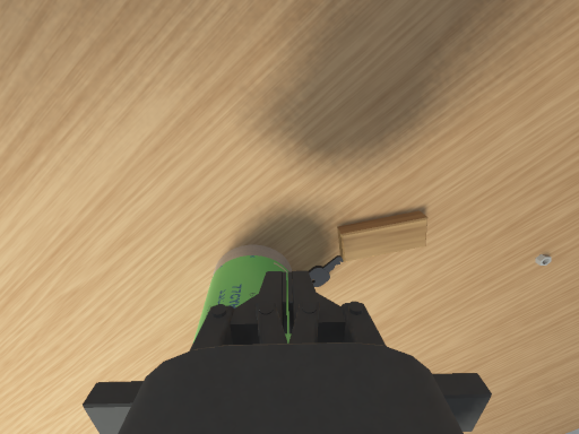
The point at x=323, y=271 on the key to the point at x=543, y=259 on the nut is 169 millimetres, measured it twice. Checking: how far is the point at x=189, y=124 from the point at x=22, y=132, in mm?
From the point at x=189, y=124 to the point at x=22, y=132 it is 85 millimetres.
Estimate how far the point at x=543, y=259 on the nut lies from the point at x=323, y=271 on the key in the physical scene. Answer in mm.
The straight-line distance between the point at x=323, y=271 on the key and the point at x=543, y=259 on the nut is 169 millimetres.
